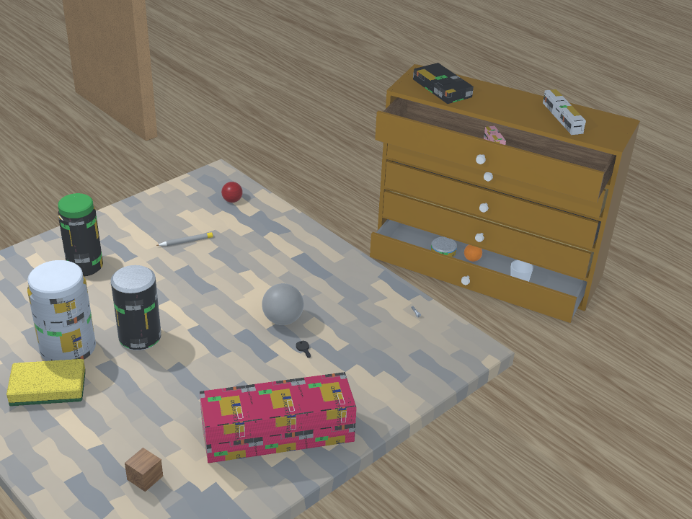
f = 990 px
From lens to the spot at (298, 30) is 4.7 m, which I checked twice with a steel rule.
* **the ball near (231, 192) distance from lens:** 1.84 m
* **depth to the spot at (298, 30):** 4.7 m
